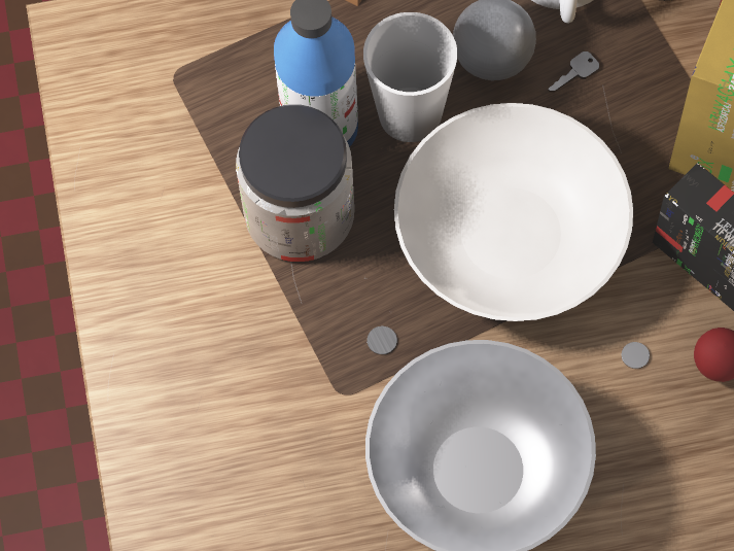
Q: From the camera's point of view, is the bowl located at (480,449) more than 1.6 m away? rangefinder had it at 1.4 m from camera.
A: No
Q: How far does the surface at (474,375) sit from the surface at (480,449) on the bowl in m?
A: Around 0.05 m
